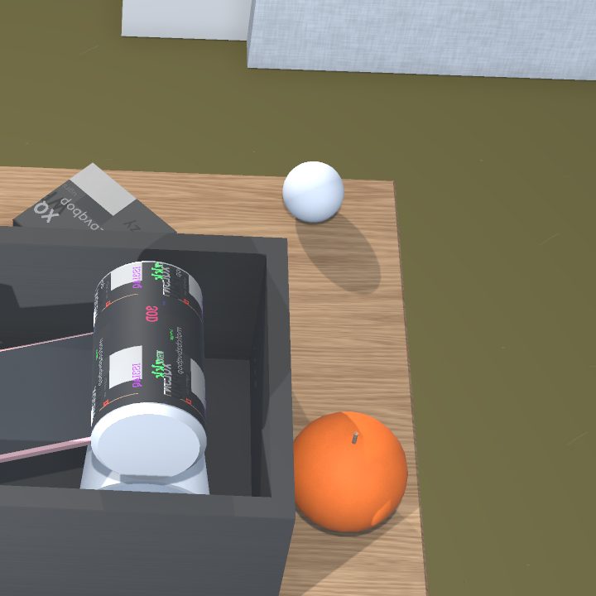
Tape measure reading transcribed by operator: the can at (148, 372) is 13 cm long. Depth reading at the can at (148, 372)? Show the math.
Physical span ≈ 13.0 cm (as stated)
Edge pixels: (149, 261), (149, 479)
Span in pixels = 479 − 261 = 218 px
Focal length ≈ 1910 px
Distance = focal length × physical span / span in pixels = 1910 × 13.0 / 218 = 113.9 cm
